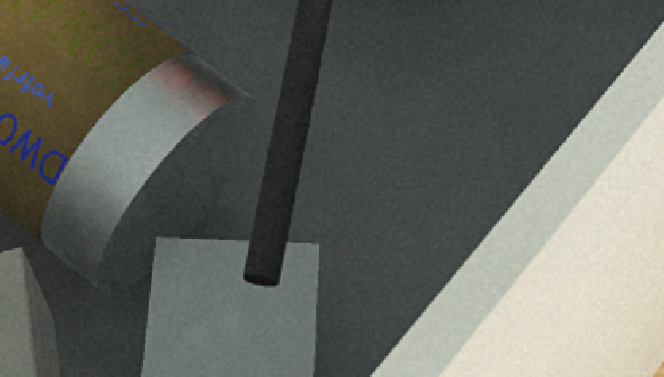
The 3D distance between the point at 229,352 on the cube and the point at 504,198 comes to 3.4 in.
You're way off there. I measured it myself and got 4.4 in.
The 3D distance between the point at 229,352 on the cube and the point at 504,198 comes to 4.4 in.
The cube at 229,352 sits 16.3 in from the camera.
